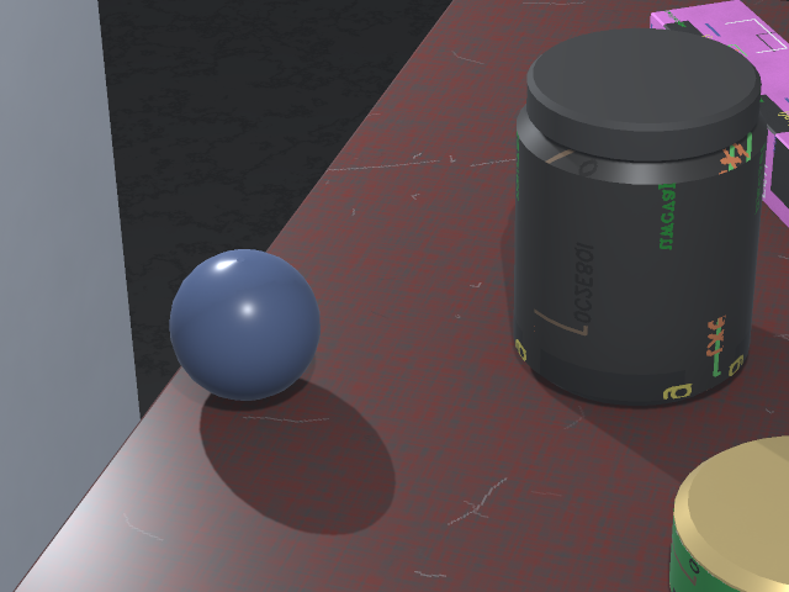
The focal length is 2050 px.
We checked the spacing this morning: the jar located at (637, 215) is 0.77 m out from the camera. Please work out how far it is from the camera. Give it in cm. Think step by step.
Distance from the camera = 77.0 cm, as given
So the depth is 77.0 cm.
